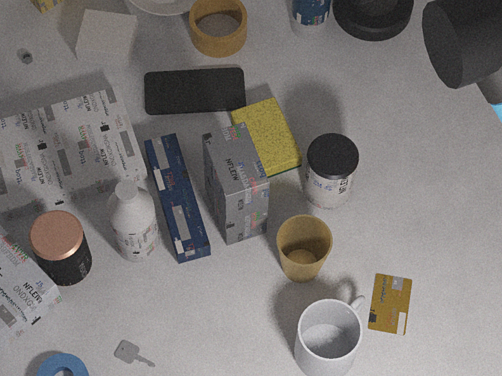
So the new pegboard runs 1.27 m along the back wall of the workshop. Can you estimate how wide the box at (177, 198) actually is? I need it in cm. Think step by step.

Depth ≈ 157.3 cm
Endpoints: (160, 202), (193, 193)
Size in pixels = √((193 - 160)² + (202 - 193)²) = 34 px
Focal length ≈ 1080 px
True size = depth × size in pixels / focal length = 157.3 × 34 / 1080 = 5.0 cm
